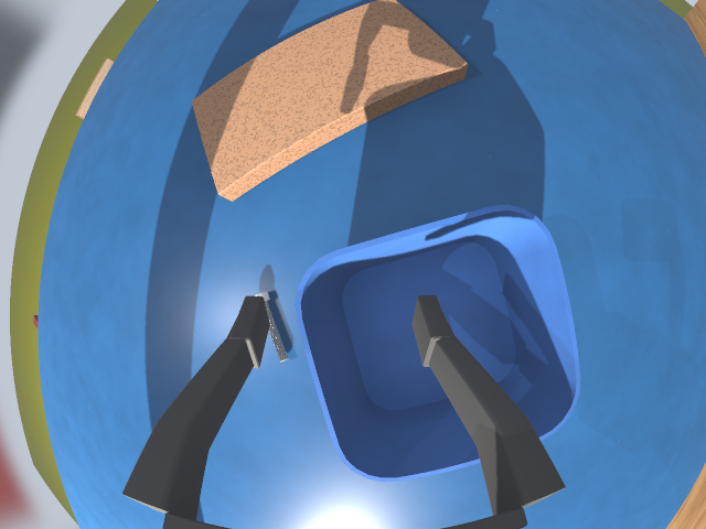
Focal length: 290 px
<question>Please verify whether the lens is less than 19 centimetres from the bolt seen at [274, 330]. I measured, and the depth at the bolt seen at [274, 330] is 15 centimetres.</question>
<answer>Yes.</answer>
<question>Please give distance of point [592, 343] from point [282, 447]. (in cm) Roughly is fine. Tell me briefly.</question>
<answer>20 centimetres</answer>
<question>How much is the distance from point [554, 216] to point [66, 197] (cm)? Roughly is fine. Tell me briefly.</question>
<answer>Straight line: 47 centimetres.</answer>
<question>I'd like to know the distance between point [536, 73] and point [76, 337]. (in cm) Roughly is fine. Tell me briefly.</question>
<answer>Straight line: 47 centimetres.</answer>
